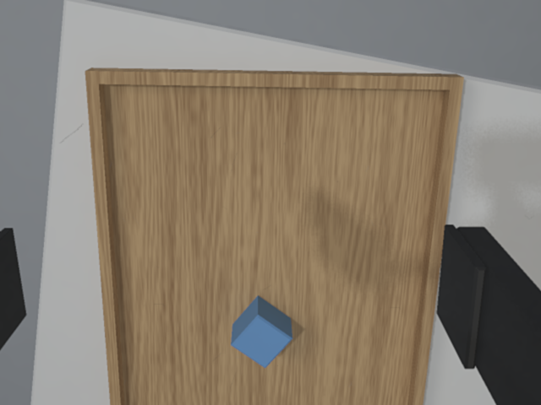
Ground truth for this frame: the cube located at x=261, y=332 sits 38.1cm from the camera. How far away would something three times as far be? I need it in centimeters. 114.3cm
